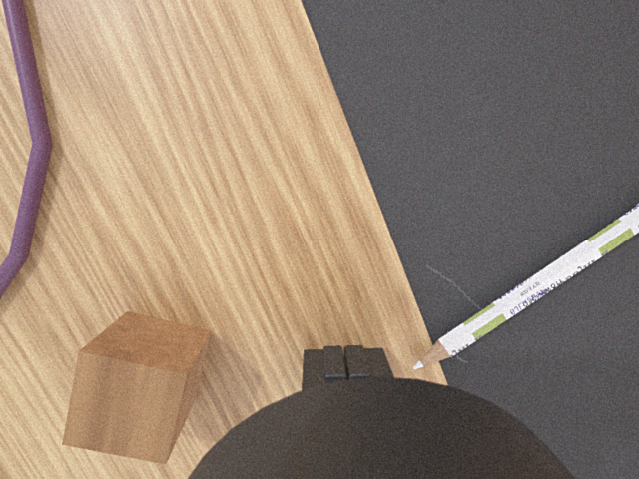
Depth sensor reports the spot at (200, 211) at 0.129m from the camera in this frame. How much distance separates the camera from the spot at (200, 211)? 0.129m
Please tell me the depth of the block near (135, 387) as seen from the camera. 0.107m
